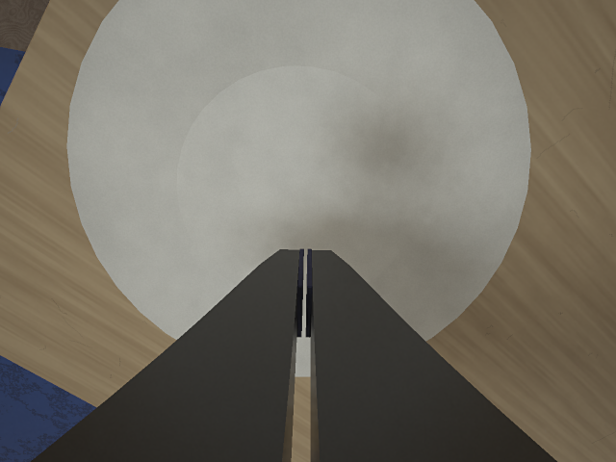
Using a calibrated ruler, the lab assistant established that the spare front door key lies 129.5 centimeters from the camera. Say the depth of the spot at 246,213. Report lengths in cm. 18.5 cm
